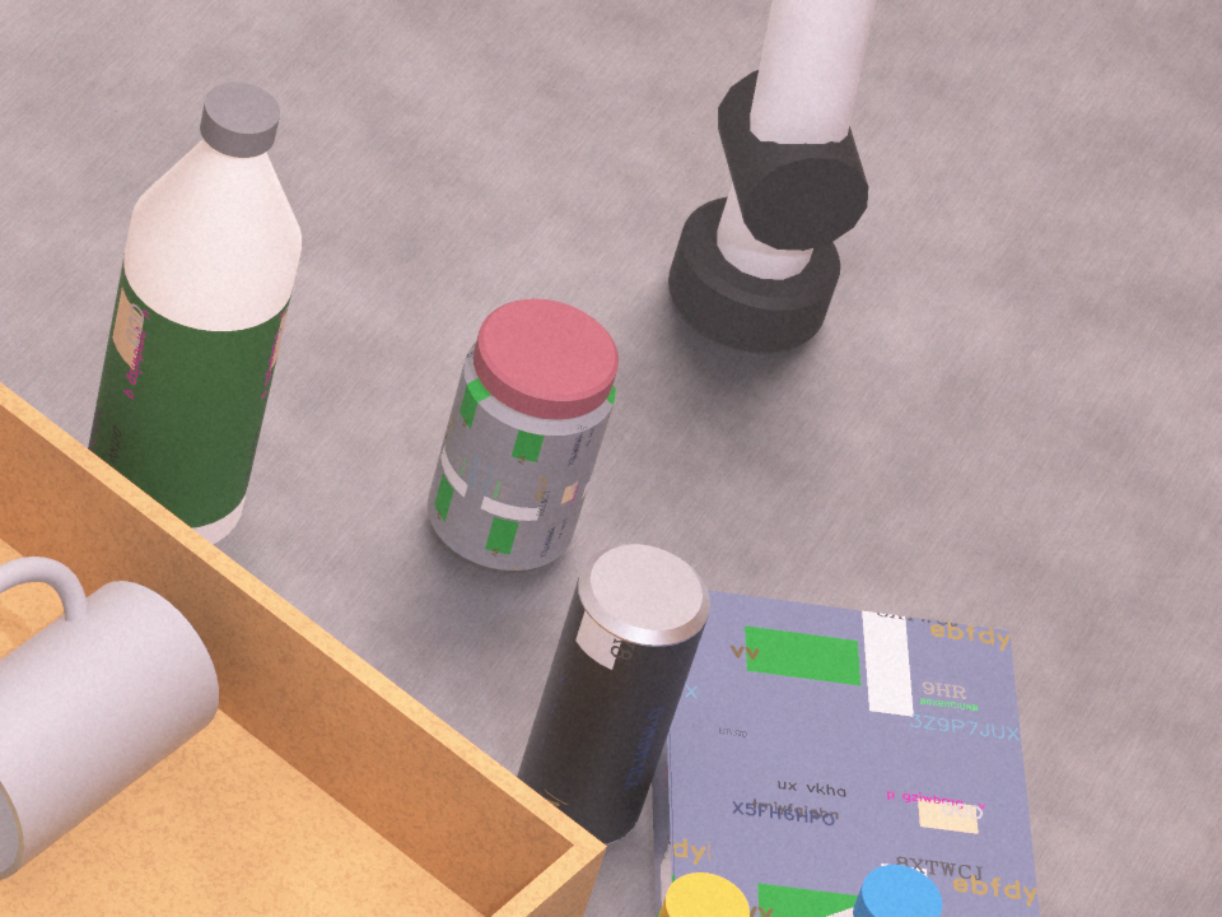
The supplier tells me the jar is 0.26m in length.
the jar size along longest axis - 0.26m.
